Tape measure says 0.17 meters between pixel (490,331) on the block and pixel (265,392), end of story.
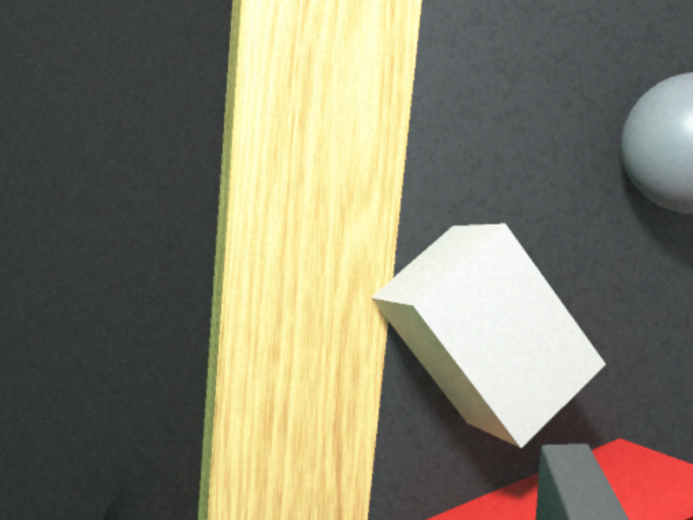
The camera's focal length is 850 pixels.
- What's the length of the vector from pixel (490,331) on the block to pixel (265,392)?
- 0.17 meters
